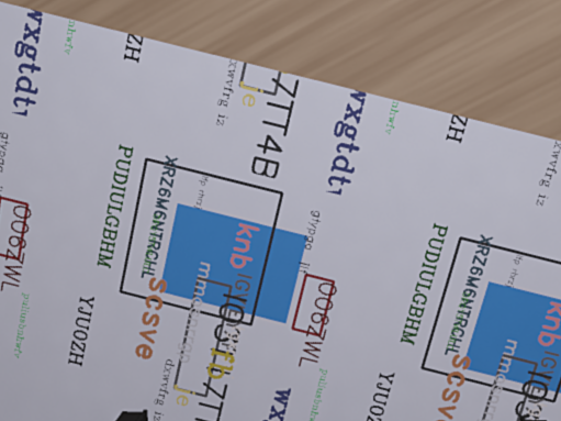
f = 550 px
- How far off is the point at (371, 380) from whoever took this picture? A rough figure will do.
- 7 inches
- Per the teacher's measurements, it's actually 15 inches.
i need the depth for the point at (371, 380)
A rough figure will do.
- 15 inches
